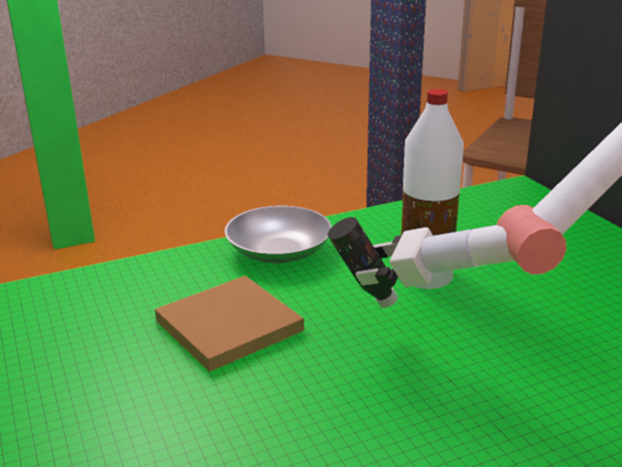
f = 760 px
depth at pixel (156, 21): 4.25 meters
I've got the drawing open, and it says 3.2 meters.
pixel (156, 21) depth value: 3.2 meters
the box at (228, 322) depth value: 0.831 meters
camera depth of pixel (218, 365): 0.784 meters
